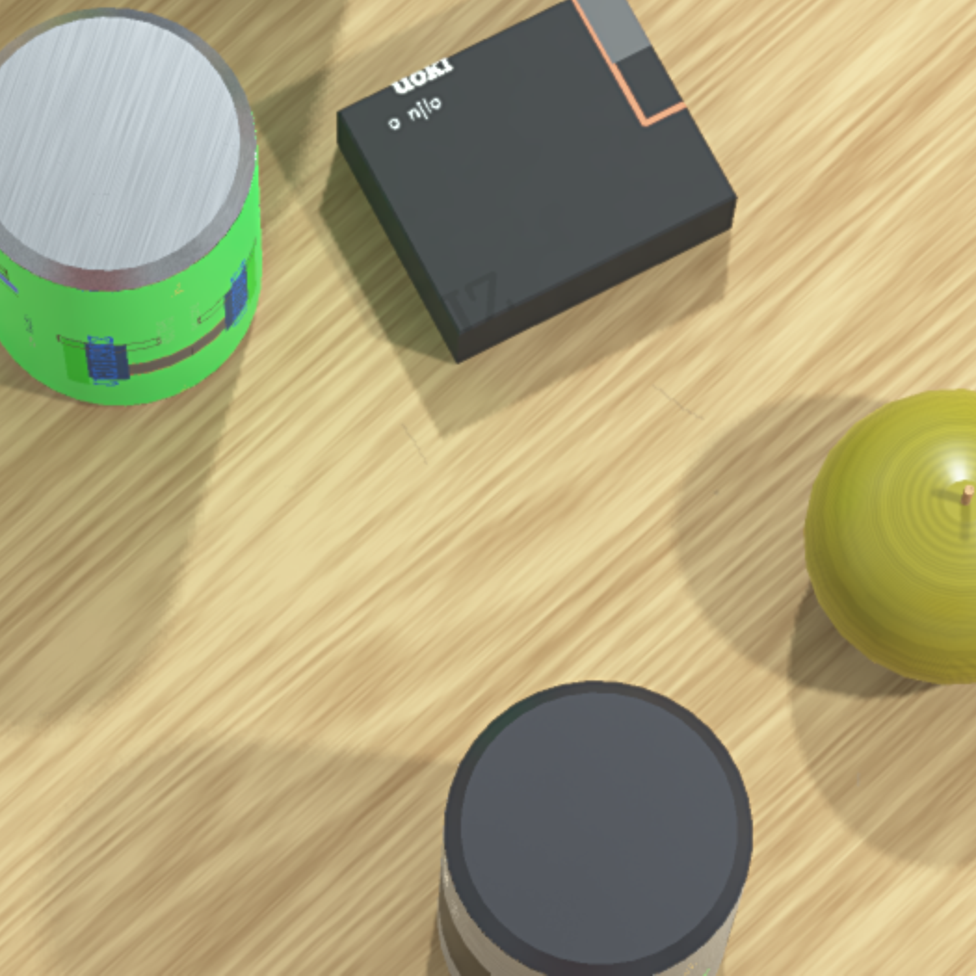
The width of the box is 0.09 m.
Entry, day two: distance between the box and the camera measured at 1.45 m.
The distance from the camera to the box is 1.45 m.
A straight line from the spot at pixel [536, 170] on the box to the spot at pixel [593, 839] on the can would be 0.19 m long.
